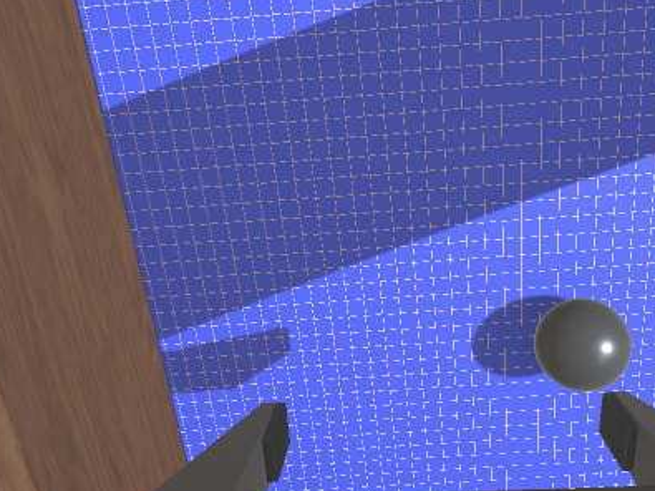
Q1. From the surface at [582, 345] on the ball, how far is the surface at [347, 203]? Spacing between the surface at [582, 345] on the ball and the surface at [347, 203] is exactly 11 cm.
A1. 11 cm

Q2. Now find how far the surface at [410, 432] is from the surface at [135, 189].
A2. 16.4 cm

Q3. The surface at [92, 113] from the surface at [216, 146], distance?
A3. 90.2 cm

